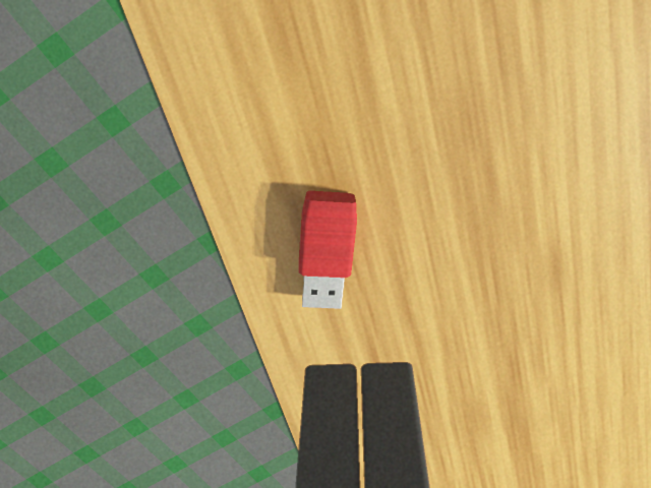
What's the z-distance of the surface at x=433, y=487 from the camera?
9.1 in
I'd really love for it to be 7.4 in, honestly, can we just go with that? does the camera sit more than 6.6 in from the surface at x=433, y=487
Yes
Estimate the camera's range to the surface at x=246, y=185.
6.8 in
